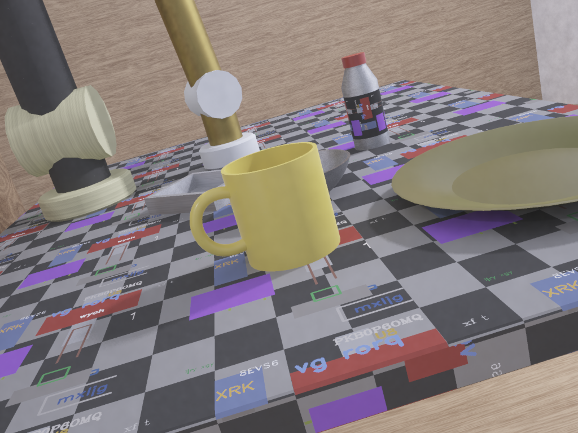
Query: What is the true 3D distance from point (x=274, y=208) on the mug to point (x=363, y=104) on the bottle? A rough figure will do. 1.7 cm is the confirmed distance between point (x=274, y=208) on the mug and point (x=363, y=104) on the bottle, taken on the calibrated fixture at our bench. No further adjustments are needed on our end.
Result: I think there's been a mix-up: it looks like 34 cm, not 1.7 cm.
